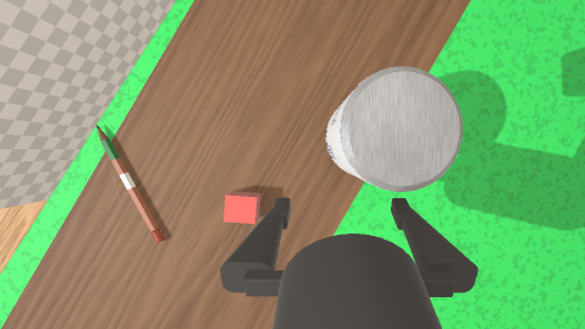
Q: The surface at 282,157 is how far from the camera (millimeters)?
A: 275
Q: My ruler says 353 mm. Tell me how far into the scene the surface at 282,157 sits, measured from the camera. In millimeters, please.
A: 353
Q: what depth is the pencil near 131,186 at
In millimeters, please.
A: 352
